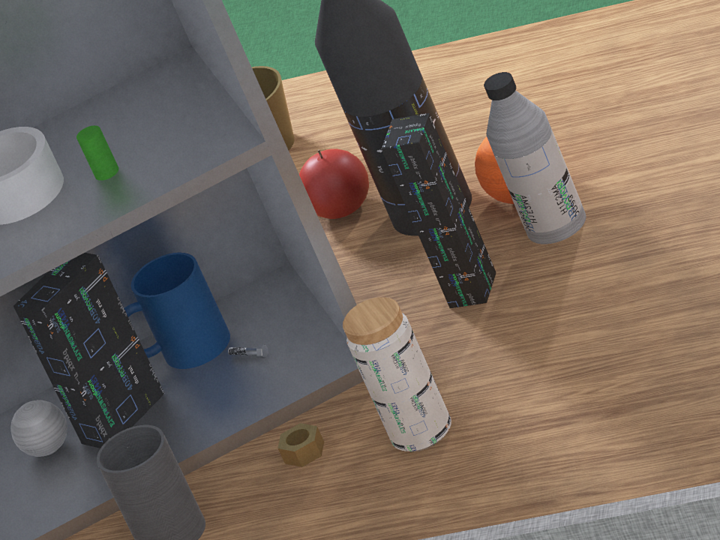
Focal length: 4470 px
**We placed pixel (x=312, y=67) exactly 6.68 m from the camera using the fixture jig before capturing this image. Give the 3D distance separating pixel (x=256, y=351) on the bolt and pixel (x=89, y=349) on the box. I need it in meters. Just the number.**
0.18

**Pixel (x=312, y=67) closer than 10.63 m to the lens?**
Yes.

